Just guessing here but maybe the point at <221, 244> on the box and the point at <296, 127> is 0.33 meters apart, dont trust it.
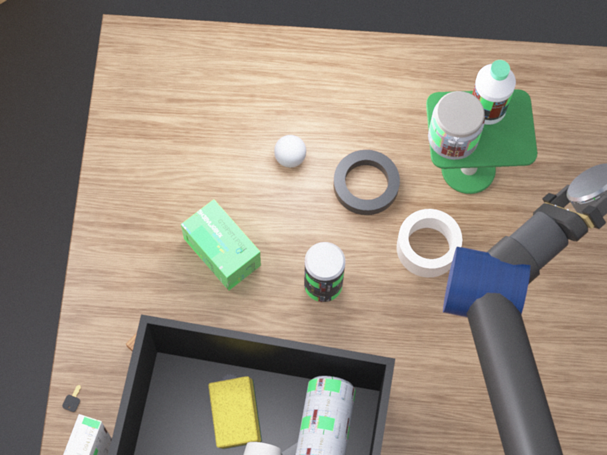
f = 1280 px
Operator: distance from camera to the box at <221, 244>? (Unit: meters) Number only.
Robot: 2.15
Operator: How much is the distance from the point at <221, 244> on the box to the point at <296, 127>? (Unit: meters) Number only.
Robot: 0.29
